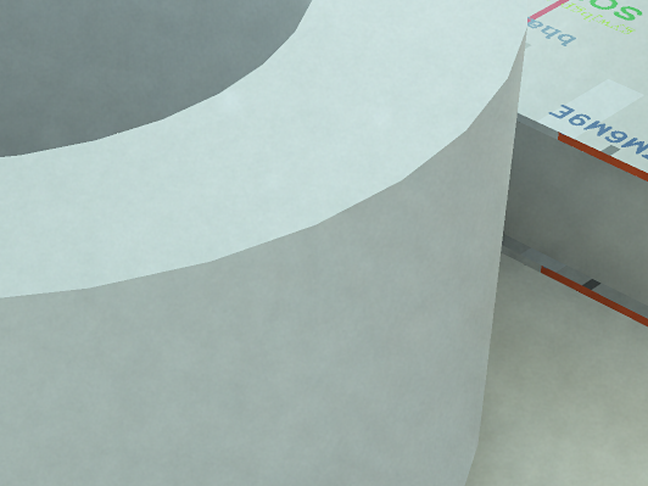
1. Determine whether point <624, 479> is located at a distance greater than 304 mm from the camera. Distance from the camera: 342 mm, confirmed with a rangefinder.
yes
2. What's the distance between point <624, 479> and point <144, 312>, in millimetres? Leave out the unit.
102
